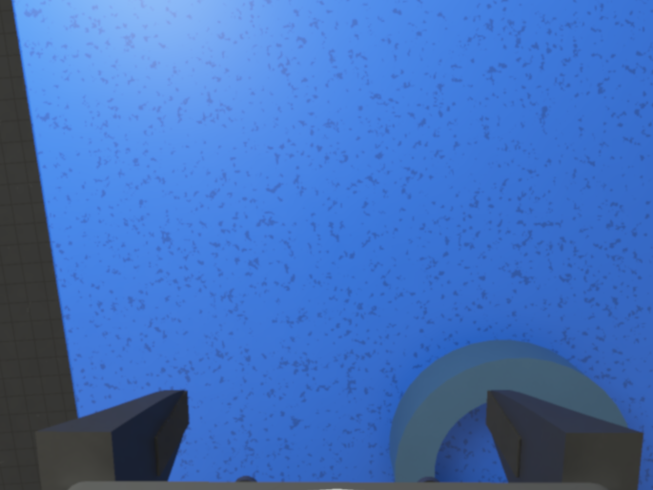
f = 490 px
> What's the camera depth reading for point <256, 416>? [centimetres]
25.6 cm or so.
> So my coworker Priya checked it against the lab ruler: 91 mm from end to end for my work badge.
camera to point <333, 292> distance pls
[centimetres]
Maybe 24.5 cm.
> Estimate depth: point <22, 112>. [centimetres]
I'd estimate 95.3 cm.
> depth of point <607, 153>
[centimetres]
Its depth is about 23.2 cm.
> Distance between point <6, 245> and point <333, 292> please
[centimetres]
About 99.4 cm.
